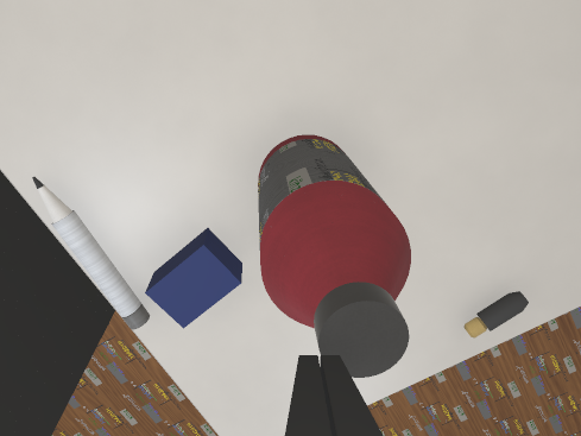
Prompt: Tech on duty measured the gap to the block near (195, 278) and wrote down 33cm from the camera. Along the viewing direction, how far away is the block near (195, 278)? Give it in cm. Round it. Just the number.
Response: 33

